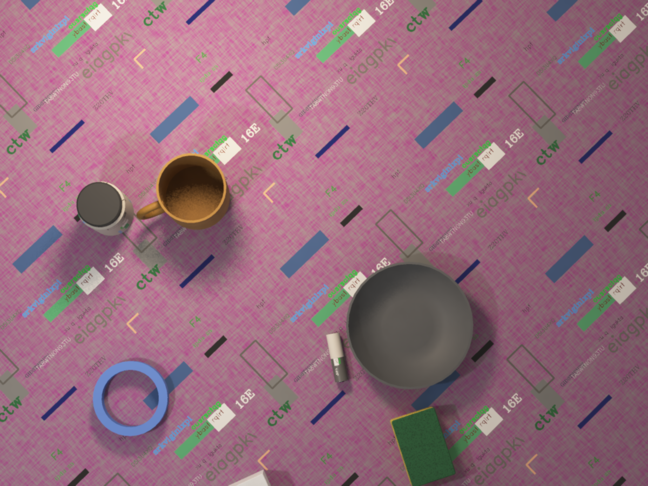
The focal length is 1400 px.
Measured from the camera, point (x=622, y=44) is 1.93 meters away.
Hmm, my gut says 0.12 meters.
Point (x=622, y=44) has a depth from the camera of 1.93 meters.
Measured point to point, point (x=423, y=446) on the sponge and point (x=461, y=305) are 0.2 meters apart.
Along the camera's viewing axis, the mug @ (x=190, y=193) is 1.9 meters out.
